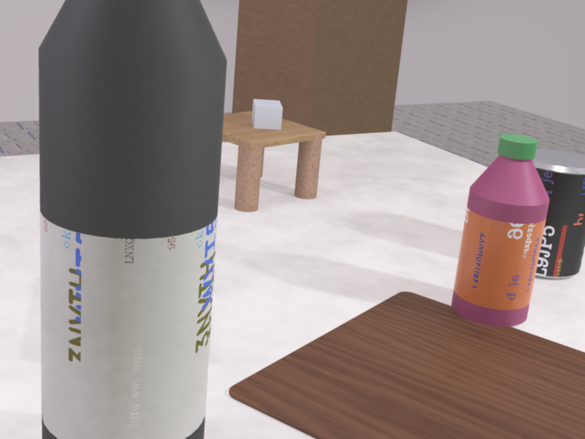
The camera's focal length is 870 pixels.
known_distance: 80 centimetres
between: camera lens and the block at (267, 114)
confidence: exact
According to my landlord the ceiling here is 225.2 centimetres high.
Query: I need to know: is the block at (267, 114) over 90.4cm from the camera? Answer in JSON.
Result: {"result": false}
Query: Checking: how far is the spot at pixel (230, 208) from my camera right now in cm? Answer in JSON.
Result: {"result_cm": 78}
